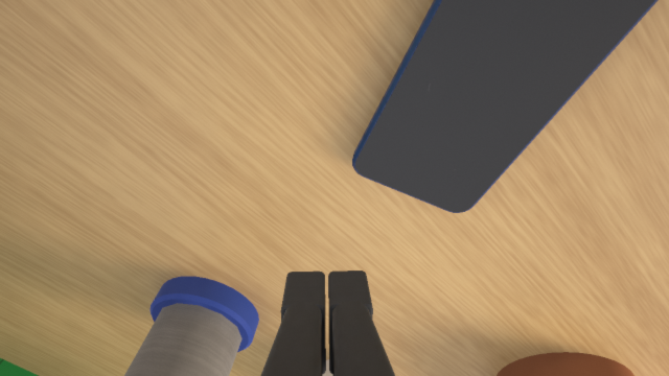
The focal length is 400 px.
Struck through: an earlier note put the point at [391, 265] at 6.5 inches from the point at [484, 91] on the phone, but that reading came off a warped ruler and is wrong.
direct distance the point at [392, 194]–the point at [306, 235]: 2.7 inches
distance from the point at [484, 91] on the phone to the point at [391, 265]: 5.5 inches
